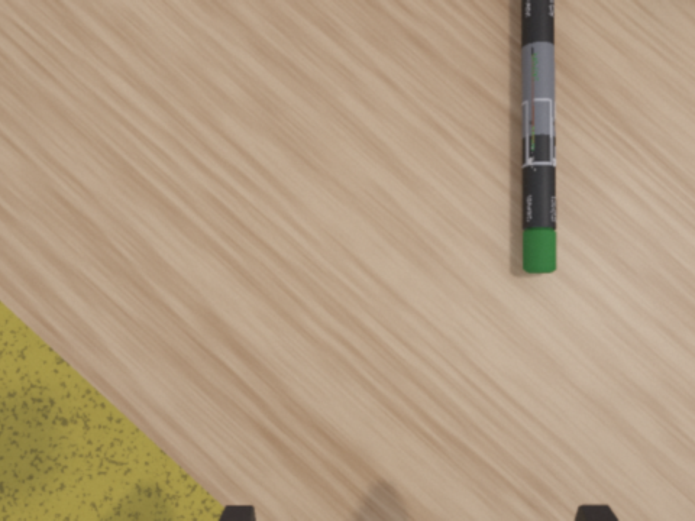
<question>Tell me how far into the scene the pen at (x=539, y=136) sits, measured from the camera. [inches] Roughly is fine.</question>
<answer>8</answer>
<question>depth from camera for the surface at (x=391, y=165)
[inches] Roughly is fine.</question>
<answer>8</answer>
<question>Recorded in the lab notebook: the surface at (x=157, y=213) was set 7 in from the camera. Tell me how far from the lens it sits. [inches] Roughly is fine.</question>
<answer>7</answer>
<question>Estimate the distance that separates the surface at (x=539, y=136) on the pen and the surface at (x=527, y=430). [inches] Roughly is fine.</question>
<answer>3</answer>
